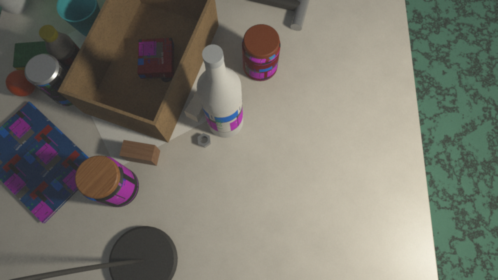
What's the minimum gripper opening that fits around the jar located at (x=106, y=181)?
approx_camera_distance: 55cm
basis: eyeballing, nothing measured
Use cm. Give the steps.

Depth: about 69.5 cm
Opposite edges: (100, 202), (114, 159)
Size in the image = sqrt((114 - 100)^2 + (202 - 159)^2) = 45 px
Focal length: about 390 px
Actual size = depth * size in the image / focal length = 69.5 * 45 / 390 = 8.0 cm
